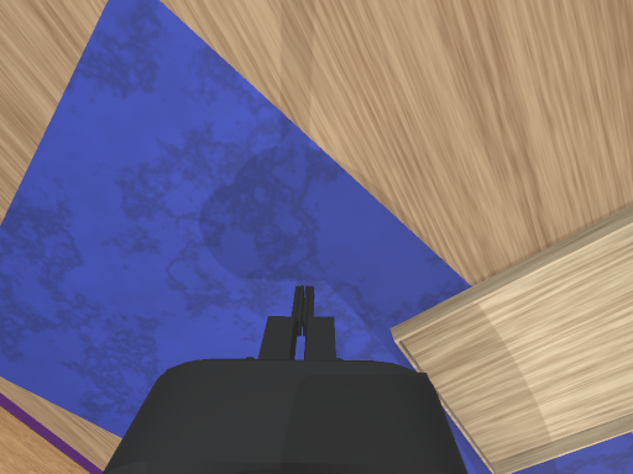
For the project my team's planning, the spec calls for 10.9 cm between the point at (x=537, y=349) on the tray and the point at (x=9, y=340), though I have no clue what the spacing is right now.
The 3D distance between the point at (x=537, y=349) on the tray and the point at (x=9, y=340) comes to 42.6 cm.
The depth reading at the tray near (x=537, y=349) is 22.3 cm.
